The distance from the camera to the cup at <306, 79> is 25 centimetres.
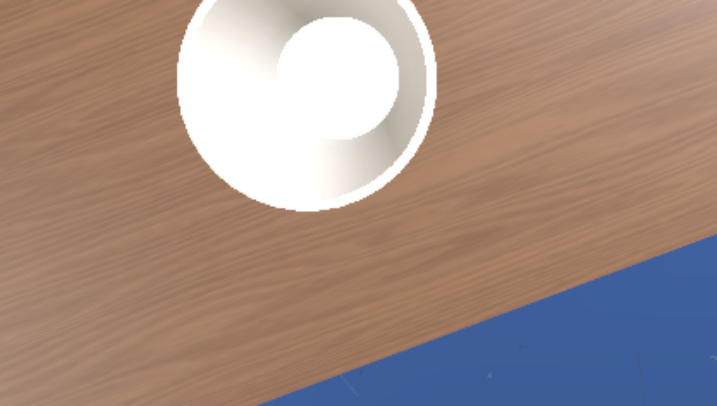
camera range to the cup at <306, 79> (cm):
25
